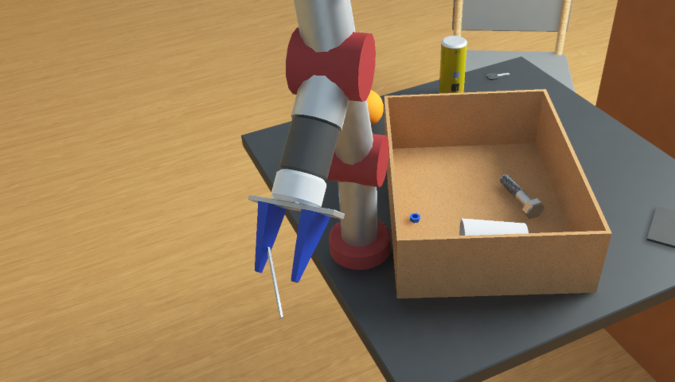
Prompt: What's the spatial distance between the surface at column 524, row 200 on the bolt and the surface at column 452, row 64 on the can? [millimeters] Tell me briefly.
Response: About 383 mm apart.

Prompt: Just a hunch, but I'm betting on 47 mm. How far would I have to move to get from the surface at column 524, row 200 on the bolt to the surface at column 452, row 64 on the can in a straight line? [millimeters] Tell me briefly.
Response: Around 383 mm.

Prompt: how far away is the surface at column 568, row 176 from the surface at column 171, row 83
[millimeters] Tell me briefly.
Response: Around 2720 mm, point to point.

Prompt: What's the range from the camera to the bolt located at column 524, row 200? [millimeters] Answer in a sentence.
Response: The bolt located at column 524, row 200 sits about 1166 mm away.

